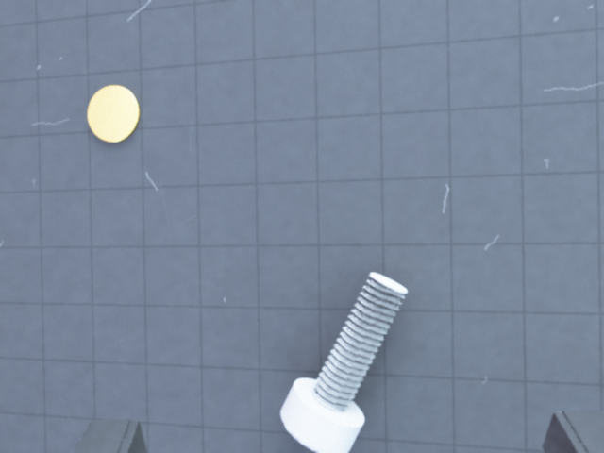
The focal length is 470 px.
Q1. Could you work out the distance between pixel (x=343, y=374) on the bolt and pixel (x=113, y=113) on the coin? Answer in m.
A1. 0.153 m

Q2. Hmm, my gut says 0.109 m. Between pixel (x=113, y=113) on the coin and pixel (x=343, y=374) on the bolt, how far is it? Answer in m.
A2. 0.153 m

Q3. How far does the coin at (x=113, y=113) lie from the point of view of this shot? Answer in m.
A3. 0.217 m

